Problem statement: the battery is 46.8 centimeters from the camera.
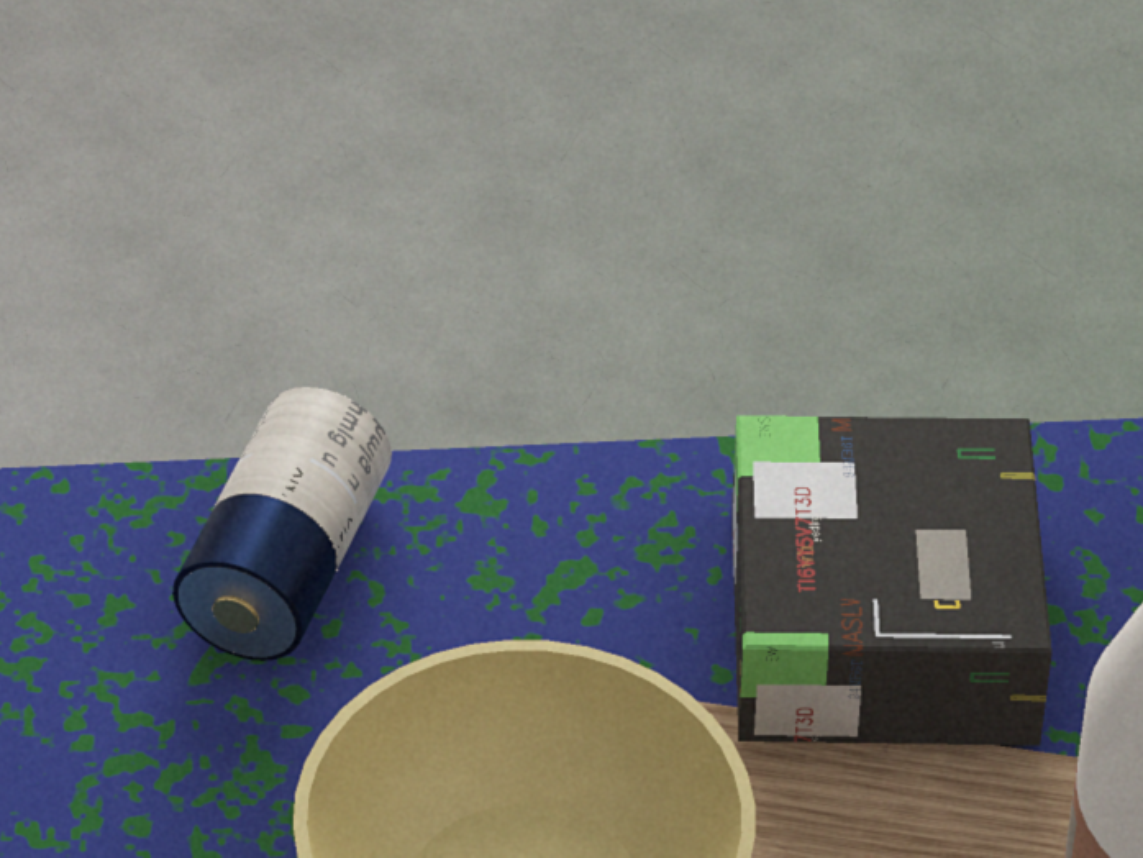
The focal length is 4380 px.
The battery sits 46.8 centimeters from the camera.
